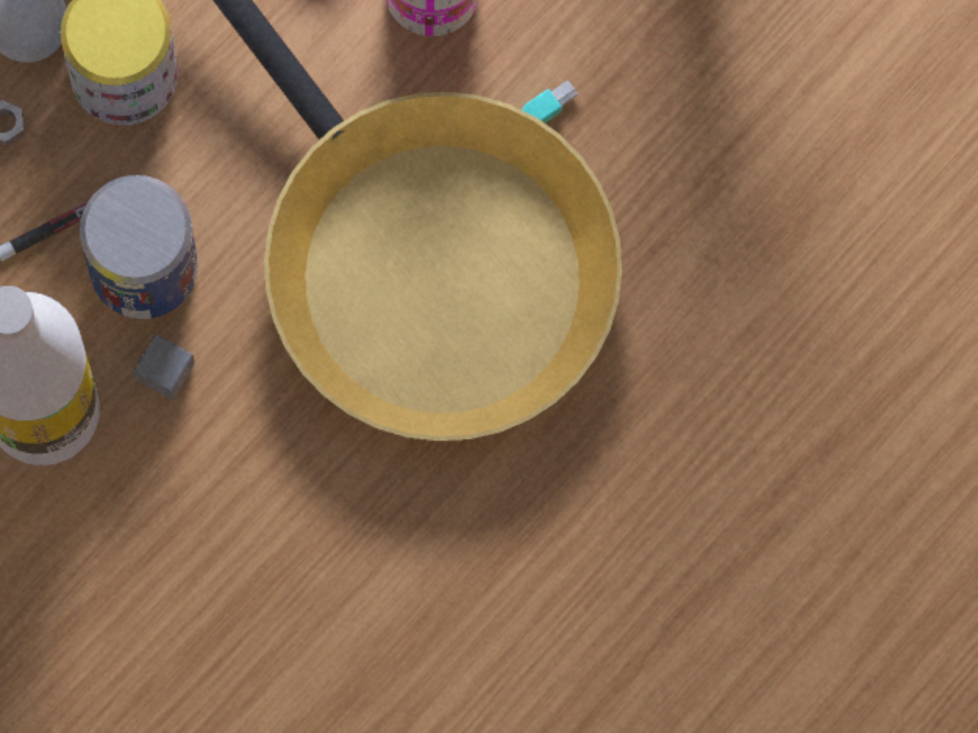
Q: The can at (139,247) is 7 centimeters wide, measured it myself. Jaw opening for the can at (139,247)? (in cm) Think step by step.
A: Real size ≈ 7.0 cm (from the question)
There's nothing to calculate: the width is 7.0 cm.
